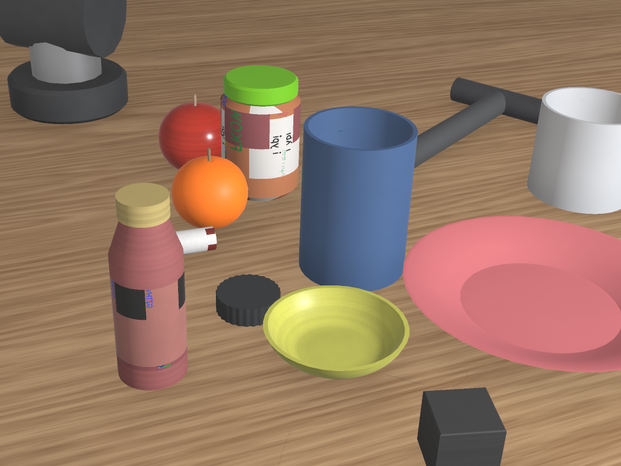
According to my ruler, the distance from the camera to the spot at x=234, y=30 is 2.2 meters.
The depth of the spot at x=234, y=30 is 2.2 meters.
